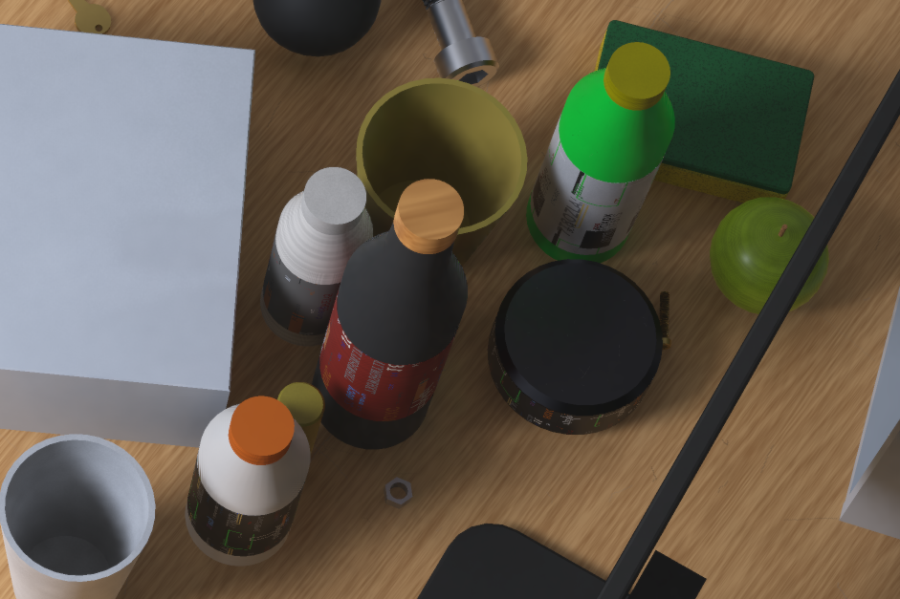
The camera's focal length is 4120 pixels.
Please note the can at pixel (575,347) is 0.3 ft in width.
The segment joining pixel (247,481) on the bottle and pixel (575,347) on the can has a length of 0.7 ft.
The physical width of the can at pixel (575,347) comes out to 0.3 ft.
